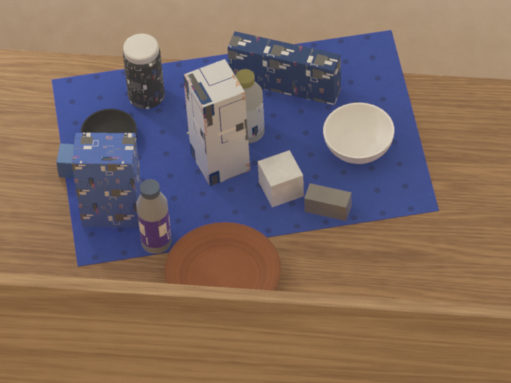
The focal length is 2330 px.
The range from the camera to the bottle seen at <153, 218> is 3.59 metres.
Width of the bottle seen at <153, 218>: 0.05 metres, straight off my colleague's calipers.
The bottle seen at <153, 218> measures 0.05 metres across.
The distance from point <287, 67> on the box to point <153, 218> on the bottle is 0.4 metres.
